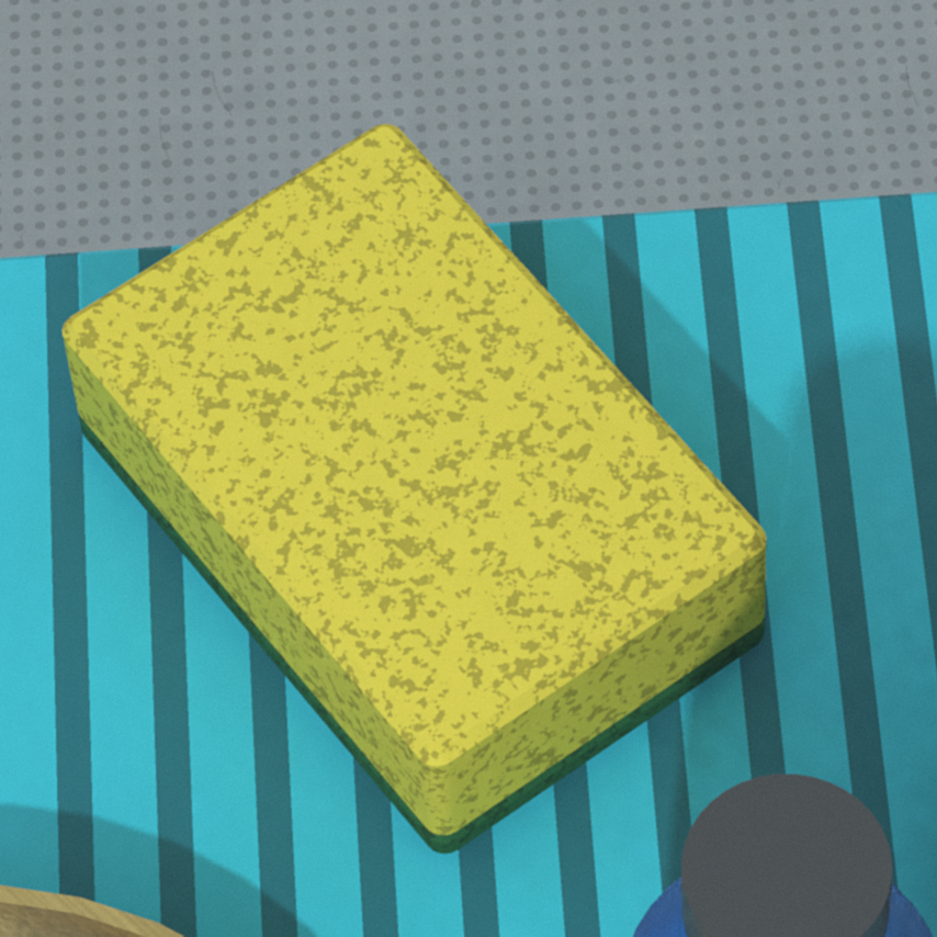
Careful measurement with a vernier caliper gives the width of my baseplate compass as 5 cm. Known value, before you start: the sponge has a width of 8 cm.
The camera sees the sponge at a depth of 90 cm.
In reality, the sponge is 8 cm wide.
